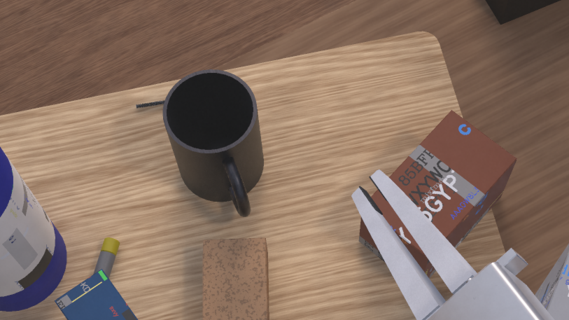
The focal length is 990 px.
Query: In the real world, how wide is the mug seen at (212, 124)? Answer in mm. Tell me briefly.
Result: 71 millimetres or so.
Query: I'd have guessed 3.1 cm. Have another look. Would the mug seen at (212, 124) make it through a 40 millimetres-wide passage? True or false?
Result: false
